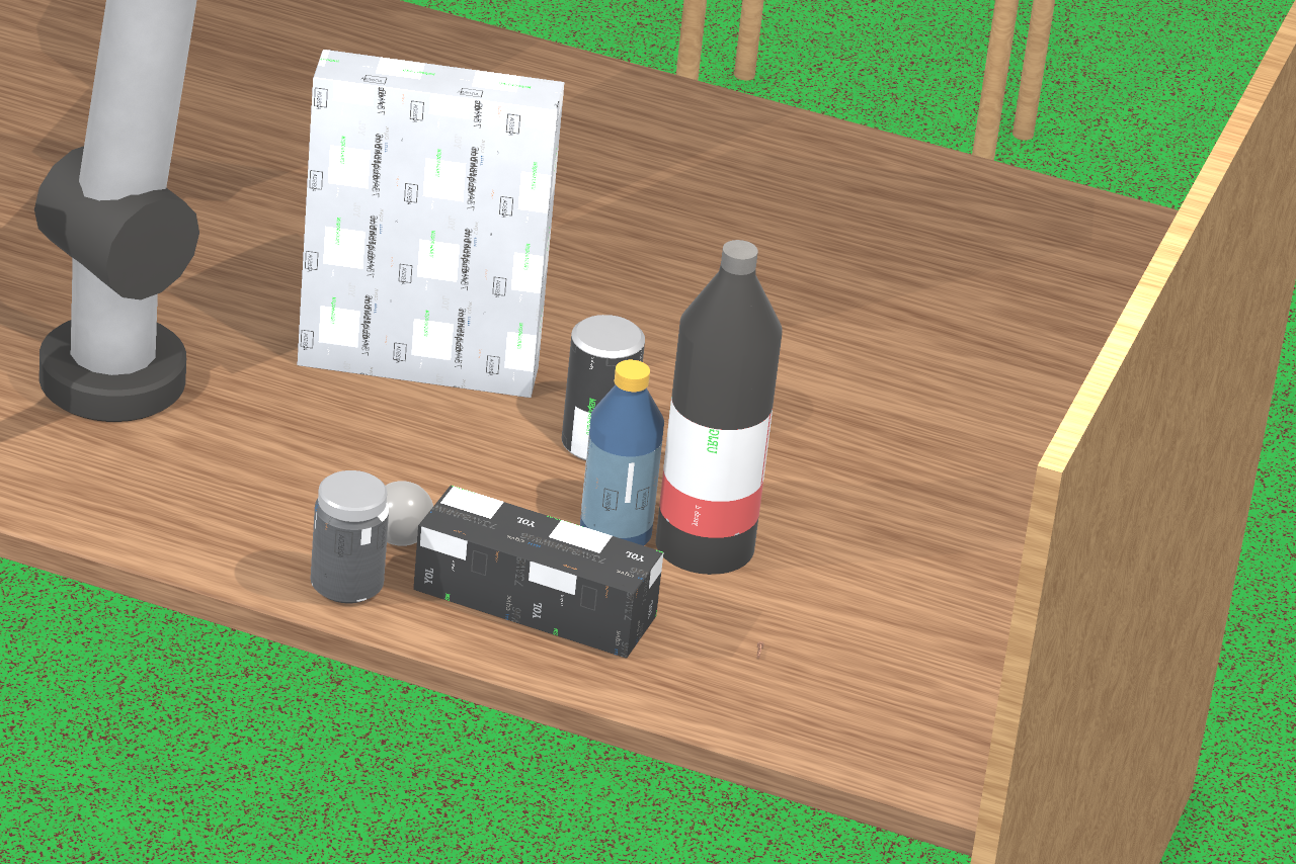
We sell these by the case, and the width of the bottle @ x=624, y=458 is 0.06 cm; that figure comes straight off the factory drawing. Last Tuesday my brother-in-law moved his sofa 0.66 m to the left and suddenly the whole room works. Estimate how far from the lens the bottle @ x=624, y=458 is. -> 4.03 m
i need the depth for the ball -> 4.03 m
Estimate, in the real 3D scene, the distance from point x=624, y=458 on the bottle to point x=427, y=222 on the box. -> 0.31 m
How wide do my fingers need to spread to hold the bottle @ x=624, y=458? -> That 0.06 cm doesn't fit this picture. I'd estimate 0.06 m.
